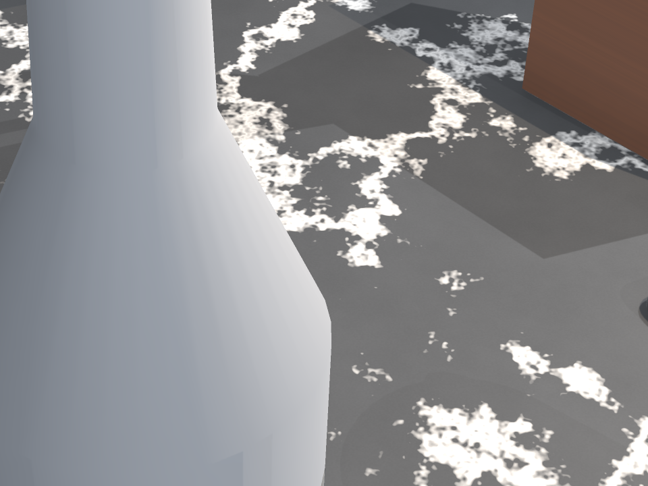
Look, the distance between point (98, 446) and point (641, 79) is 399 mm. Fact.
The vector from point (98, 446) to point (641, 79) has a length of 399 mm.
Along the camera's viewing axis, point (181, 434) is 245 mm out.
